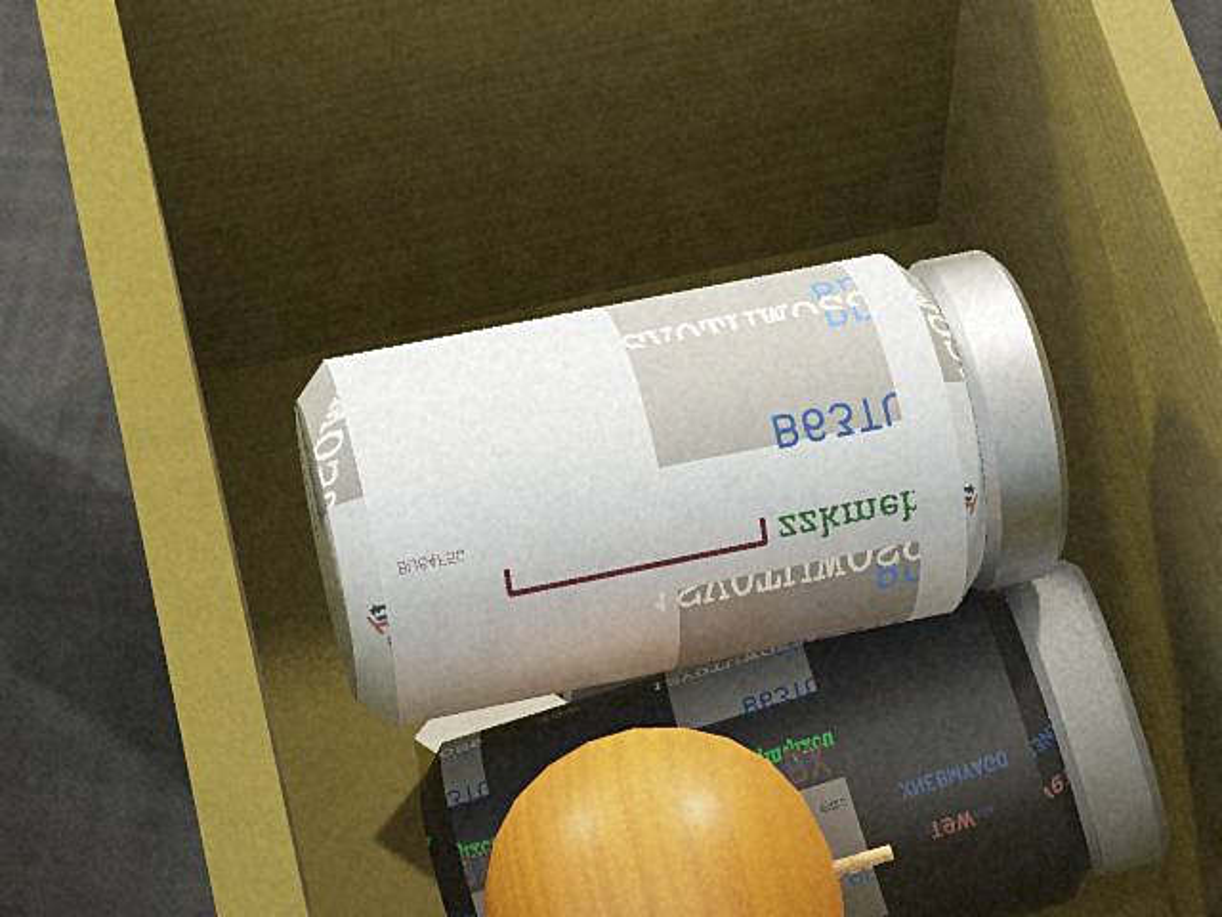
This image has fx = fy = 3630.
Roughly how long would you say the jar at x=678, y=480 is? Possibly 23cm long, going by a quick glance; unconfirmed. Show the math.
Depth ≈ 63.5 cm
Endpoints: (317, 552), (1056, 404)
Span in the image = √((1056 − 317)² + (552 − 404)²) = 754 px
Actual span = depth × span in the image / focal length = 63.5 × 754 / 3630 = 13.2 cm
